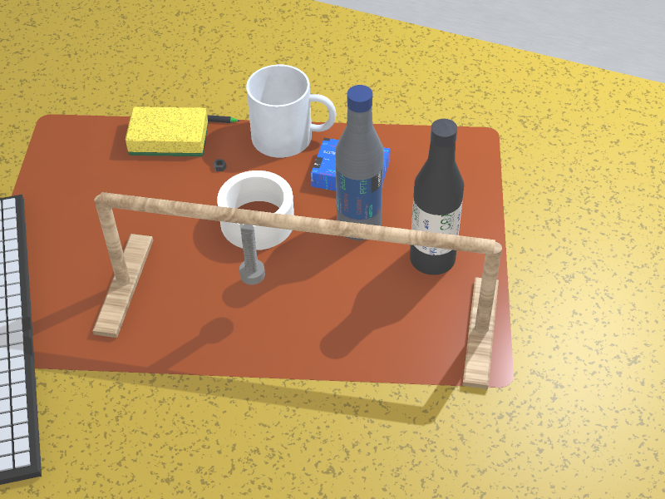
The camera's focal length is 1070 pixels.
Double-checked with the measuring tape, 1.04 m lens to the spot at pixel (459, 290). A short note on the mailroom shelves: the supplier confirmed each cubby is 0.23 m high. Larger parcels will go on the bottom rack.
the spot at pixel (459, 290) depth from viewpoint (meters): 1.04
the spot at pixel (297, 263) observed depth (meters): 1.07
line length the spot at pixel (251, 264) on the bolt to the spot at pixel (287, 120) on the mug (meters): 0.21
